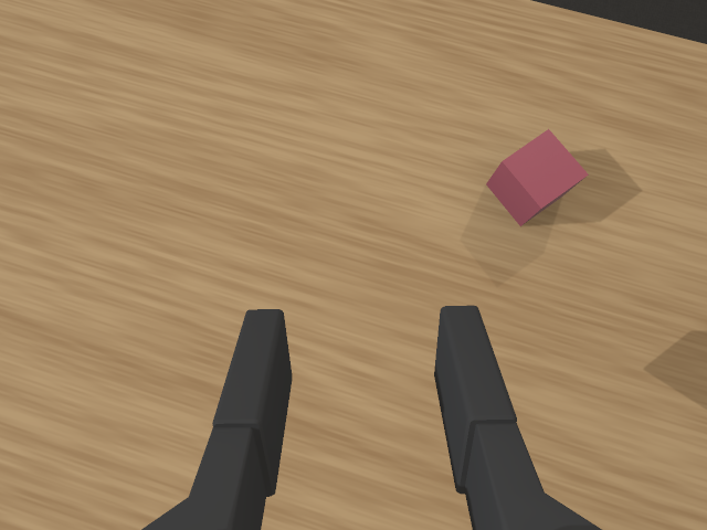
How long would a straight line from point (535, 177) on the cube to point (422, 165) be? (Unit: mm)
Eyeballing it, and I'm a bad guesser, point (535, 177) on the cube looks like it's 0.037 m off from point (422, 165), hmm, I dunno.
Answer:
59
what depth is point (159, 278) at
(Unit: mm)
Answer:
244
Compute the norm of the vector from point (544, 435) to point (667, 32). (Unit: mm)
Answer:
1160
